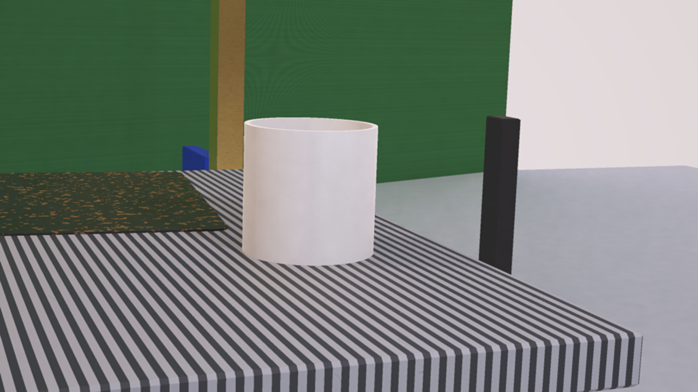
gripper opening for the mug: 0.082 metres
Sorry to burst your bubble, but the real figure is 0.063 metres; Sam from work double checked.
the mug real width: 0.063 metres
